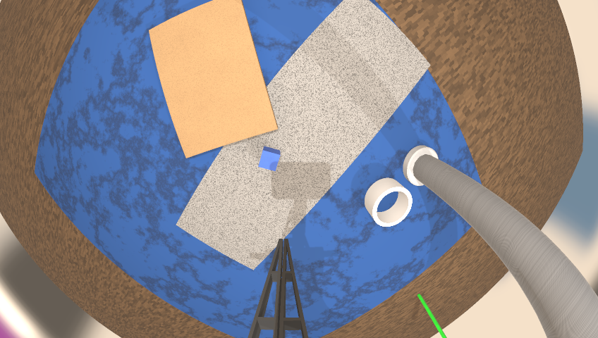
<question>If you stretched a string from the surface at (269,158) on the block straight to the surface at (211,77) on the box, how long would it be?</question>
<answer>roughly 6.8 inches</answer>
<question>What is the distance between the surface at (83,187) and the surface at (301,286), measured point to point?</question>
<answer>roughly 25.9 inches</answer>
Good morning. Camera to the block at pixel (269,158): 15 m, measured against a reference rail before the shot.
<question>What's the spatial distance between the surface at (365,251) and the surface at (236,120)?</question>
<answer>roughly 17.1 inches</answer>
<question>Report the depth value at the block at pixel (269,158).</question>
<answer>About 15 inches, going by the photo. Is 15 m a typo?</answer>
